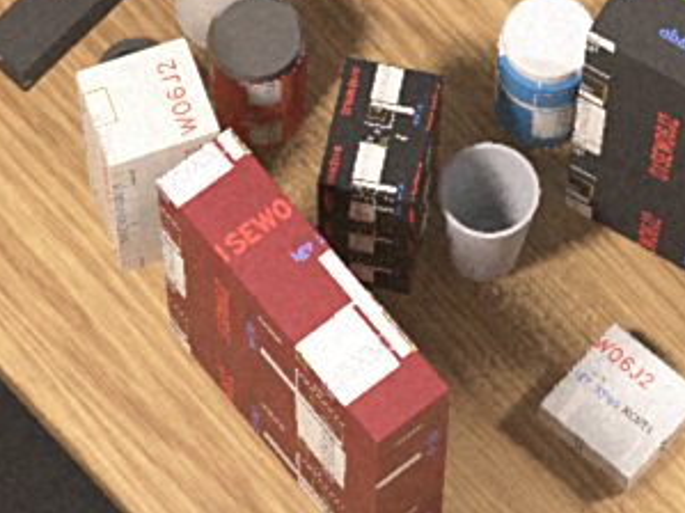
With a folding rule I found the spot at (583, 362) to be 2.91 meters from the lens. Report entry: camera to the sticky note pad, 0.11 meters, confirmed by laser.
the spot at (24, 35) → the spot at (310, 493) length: 0.34 meters
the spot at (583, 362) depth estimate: 2.91 meters
